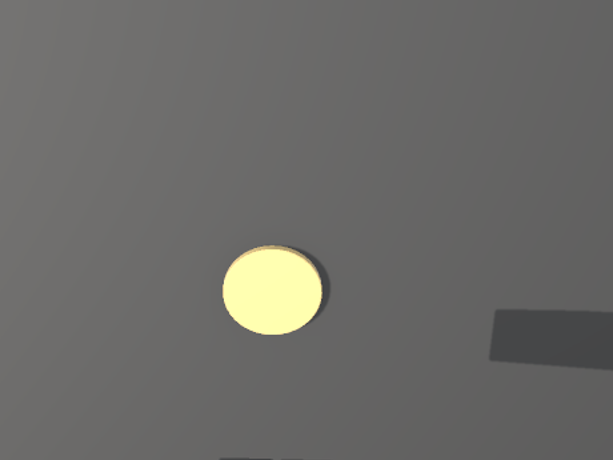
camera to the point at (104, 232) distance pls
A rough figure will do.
roughly 15 centimetres
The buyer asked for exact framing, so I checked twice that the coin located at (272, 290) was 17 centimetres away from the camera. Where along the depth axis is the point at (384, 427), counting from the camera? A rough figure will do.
roughly 19 centimetres
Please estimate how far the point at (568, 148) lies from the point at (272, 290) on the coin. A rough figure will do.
roughly 7 centimetres
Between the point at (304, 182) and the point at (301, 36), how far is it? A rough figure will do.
roughly 3 centimetres
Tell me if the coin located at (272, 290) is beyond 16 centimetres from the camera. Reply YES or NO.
YES
